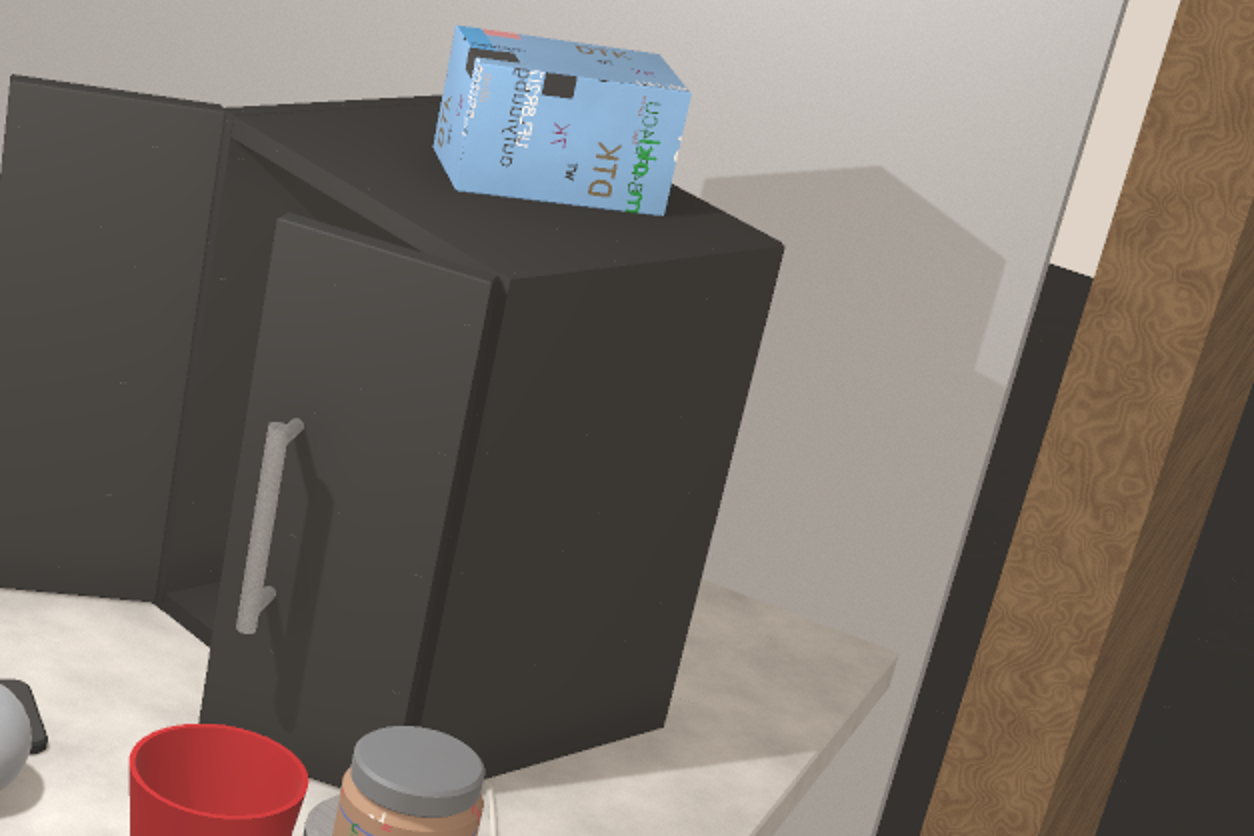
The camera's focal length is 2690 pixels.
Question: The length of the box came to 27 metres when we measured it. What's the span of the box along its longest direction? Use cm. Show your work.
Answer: 27 metres can't be right, so I'll go by the picture.
Depth ~ 150.1 cm
Edge pixels: (441, 105), (681, 140)
Apparent span = sqrt((681 - 441)**2 + (140 - 105)**2) = 243 px
True span = depth * apparent span / focal length = 150.1 * 243 / 2690 = 13.6 cm
